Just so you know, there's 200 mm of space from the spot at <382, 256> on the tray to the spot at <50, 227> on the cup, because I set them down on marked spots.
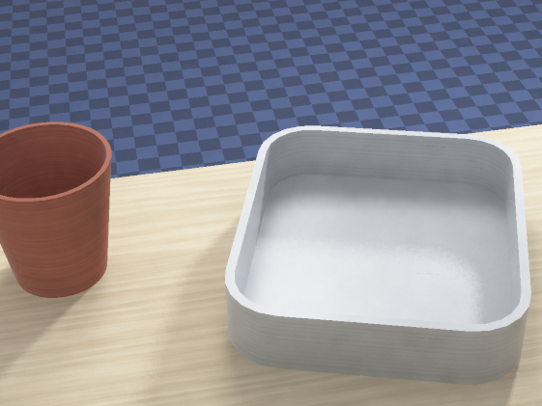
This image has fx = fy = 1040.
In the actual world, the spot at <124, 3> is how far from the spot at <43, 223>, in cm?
195.6
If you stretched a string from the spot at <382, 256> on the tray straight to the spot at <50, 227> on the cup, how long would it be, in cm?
20
